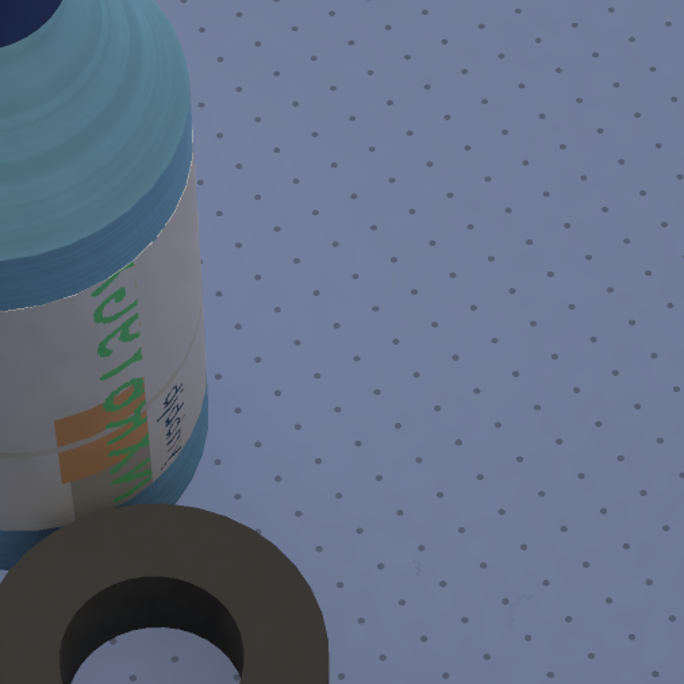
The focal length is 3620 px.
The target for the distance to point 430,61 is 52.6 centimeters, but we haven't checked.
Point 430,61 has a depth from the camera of 71.6 centimeters.
